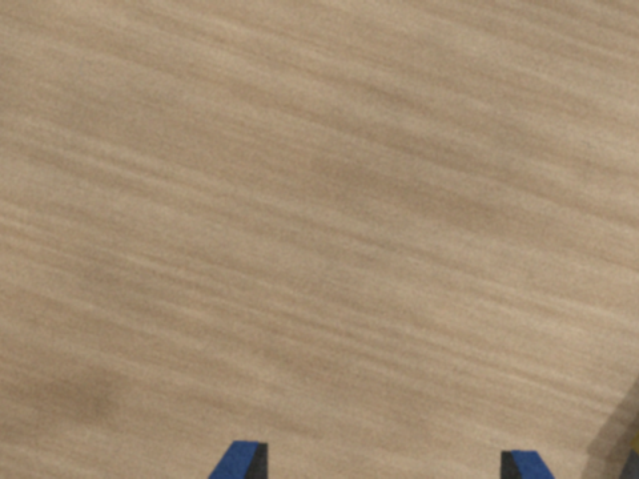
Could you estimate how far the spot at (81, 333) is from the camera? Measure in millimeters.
Its depth is about 250 millimeters.
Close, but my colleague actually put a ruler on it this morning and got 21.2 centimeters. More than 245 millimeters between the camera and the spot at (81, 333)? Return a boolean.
false
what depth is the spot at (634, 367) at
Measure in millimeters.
Depth: 199 millimeters.
